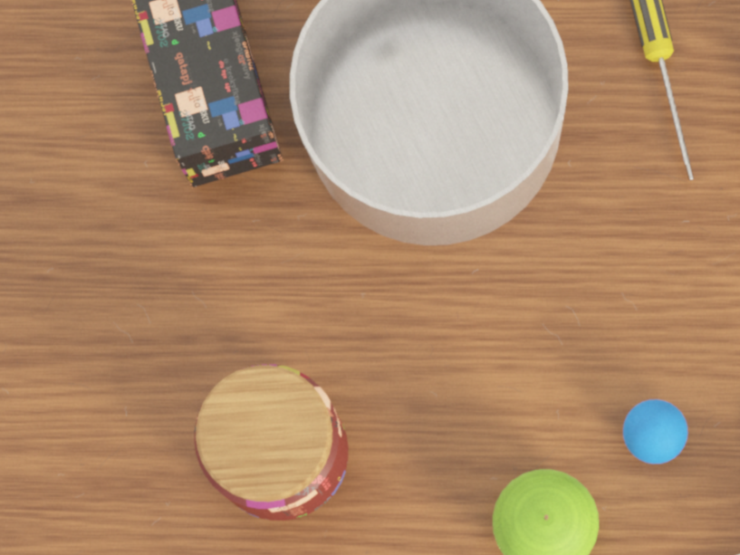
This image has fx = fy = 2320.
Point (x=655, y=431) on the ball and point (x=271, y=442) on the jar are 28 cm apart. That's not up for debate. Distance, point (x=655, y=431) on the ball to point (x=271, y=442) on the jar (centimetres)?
28
